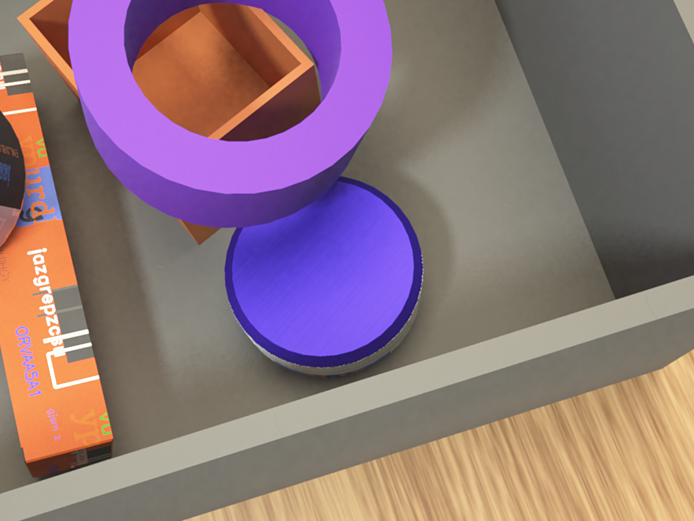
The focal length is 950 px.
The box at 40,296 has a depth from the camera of 39.2 centimetres.
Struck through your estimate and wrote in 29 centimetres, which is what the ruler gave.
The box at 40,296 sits 29 centimetres from the camera.
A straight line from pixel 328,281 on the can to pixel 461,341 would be 5.2 centimetres long.
